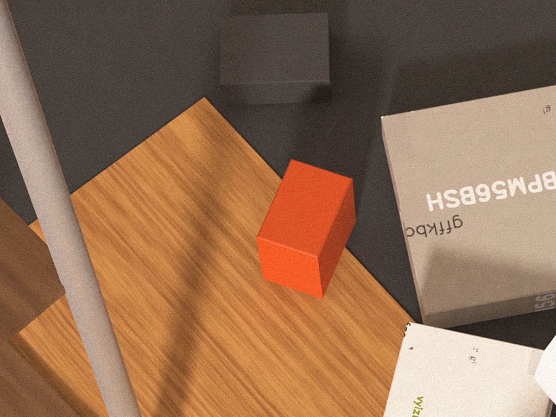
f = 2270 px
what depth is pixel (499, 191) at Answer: I'd estimate 54.9in.
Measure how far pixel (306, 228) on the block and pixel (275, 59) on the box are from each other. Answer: Estimated: 5.6in.
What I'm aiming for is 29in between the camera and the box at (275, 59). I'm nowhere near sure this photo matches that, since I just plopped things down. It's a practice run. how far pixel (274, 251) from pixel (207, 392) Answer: They're about 3.8in apart.
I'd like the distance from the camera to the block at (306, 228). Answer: Roughly 53.3in from the viewpoint.
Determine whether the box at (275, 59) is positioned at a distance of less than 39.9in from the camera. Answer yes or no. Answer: no
